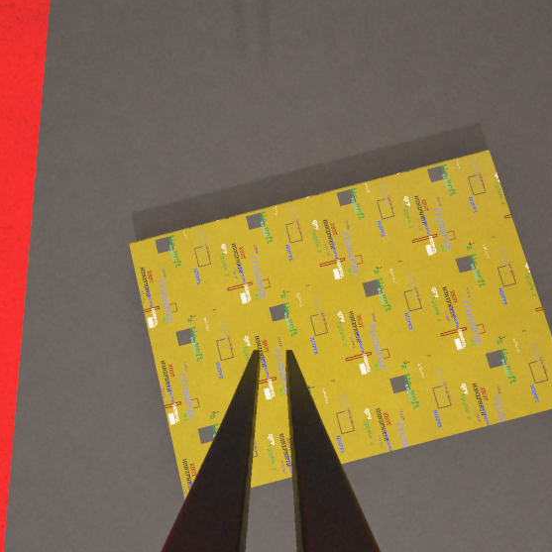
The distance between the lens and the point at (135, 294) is 260 mm.
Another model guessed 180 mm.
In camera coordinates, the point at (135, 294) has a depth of 260 mm.
